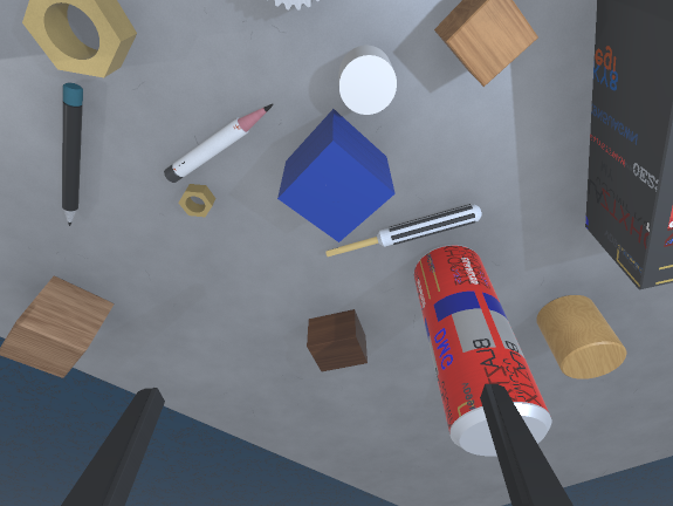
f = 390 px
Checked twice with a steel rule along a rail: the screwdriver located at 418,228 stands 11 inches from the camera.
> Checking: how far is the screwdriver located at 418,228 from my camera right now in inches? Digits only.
11
